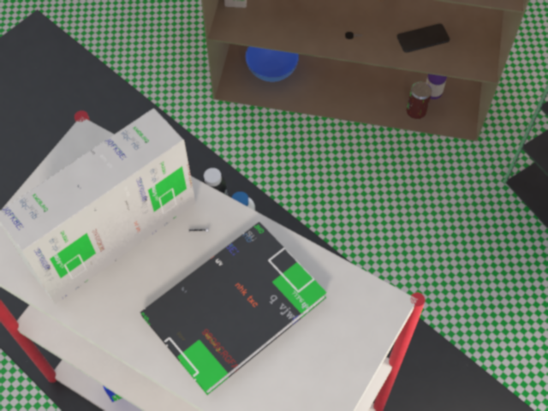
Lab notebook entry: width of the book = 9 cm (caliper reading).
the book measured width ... 9 cm
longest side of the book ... 13 cm
